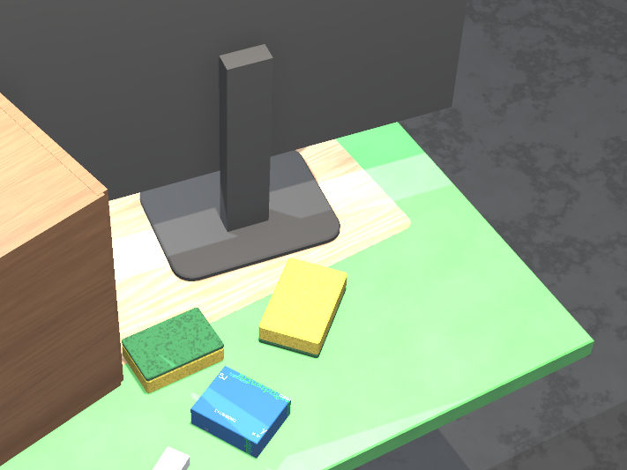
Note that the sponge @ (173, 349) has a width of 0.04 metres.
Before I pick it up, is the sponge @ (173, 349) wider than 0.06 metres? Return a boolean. False
